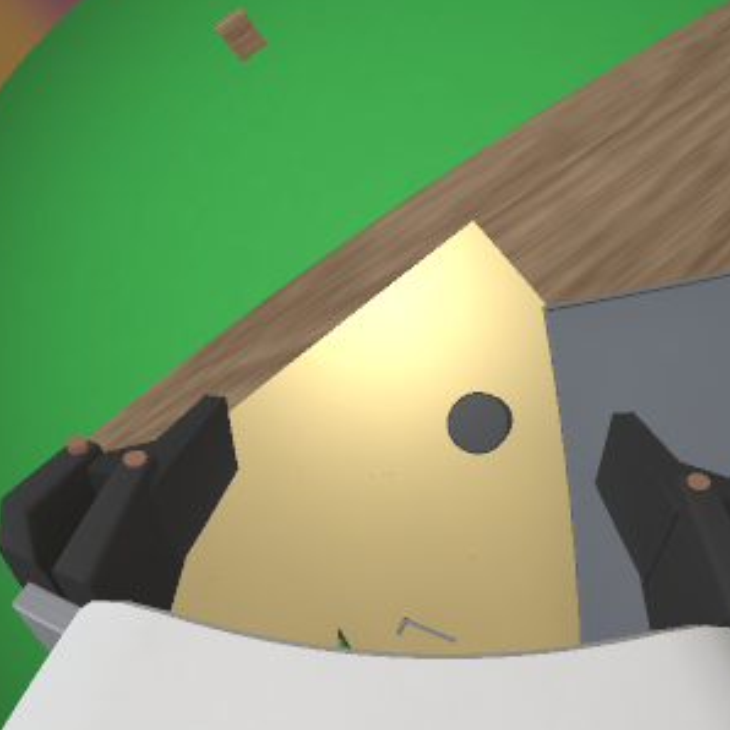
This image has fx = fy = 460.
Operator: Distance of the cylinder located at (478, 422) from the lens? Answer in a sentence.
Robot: The distance between the lens and the cylinder located at (478, 422) is 23 centimetres.
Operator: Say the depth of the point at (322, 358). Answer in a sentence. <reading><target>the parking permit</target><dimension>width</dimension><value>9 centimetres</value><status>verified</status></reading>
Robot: Measured from the camera, the point at (322, 358) is 32 centimetres away.
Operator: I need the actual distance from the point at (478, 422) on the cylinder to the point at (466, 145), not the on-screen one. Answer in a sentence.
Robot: The distance from the point at (478, 422) on the cylinder to the point at (466, 145) is 116 centimetres.
